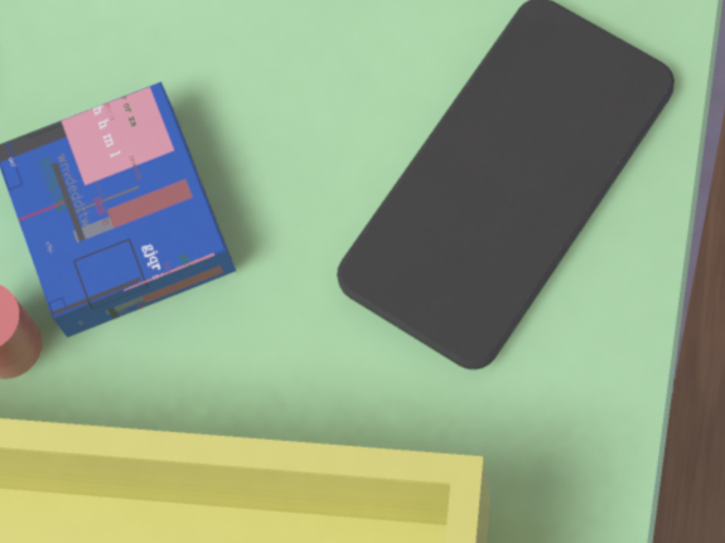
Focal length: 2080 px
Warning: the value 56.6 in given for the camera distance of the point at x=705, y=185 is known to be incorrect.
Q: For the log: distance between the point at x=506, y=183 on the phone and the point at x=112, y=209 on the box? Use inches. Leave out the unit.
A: 6.2
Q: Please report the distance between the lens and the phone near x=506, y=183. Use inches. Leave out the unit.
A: 32.9
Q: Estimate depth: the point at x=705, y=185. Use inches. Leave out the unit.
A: 44
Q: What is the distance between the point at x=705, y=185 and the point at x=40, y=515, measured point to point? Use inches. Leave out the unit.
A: 18
